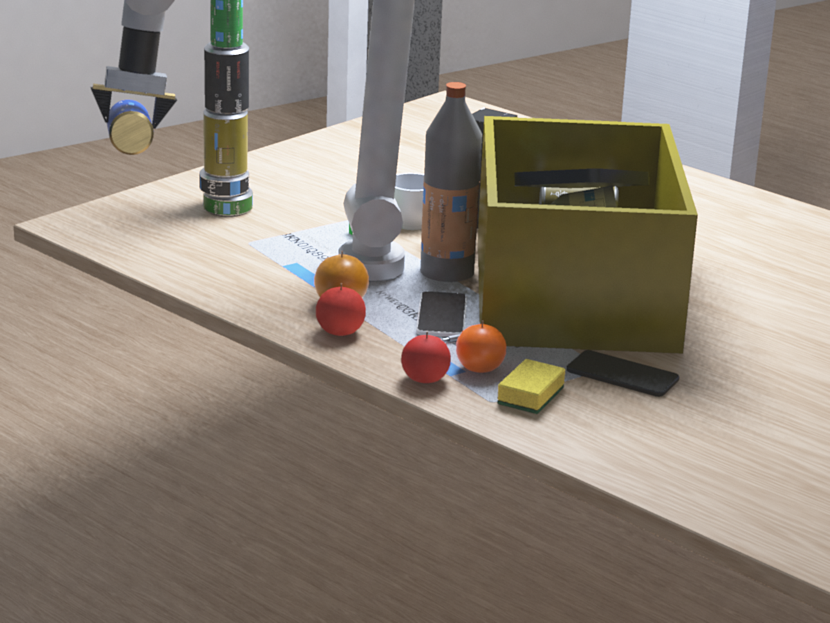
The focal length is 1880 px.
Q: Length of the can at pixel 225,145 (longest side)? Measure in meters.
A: 0.11 metres
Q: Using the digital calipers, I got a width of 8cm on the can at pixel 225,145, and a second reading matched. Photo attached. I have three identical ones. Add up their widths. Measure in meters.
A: 0.24 metres
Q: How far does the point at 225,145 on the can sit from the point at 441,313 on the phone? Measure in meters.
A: 0.59 metres
